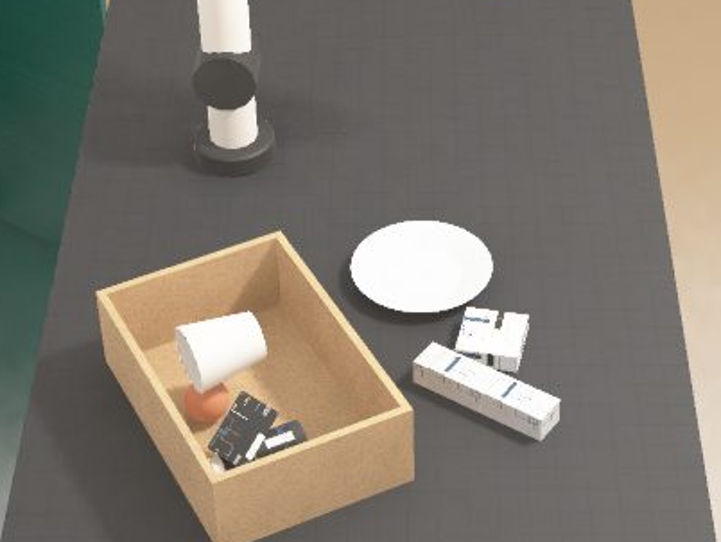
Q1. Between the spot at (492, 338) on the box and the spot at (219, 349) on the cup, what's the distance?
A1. 0.38 meters

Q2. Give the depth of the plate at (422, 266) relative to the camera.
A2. 2.82 meters

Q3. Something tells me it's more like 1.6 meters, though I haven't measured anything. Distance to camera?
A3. 2.82 meters

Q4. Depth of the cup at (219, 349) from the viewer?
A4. 2.51 meters

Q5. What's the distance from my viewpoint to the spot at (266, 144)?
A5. 2.99 meters

